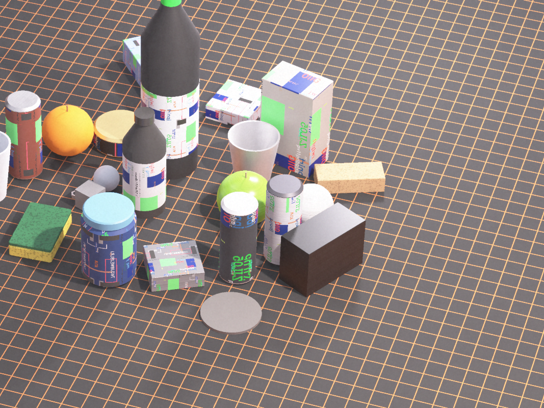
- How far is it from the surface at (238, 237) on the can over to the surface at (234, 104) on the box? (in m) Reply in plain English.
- A string stretched from the surface at (238, 237) on the can to the surface at (234, 104) on the box would measure 0.41 metres.
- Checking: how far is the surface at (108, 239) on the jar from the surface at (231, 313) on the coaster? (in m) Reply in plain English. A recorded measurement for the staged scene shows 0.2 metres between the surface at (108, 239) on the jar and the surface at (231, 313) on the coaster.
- Taking depth into account, the surface at (108, 239) on the jar and the surface at (231, 313) on the coaster are 0.2 metres apart.
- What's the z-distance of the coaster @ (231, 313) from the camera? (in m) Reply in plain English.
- Relative to the camera, the coaster @ (231, 313) sits at a depth of 3.09 metres.
